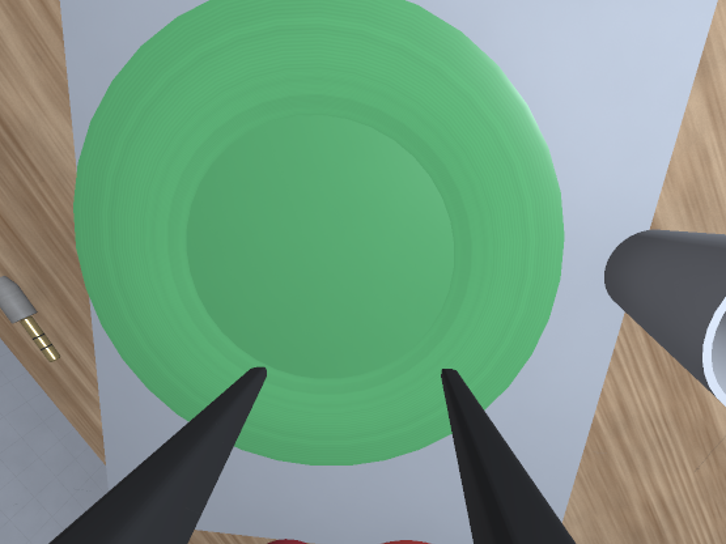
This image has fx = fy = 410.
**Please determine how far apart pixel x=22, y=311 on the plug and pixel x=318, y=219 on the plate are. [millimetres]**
182 mm

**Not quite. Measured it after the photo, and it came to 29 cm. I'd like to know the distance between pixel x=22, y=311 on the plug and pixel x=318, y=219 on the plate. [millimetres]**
290 mm

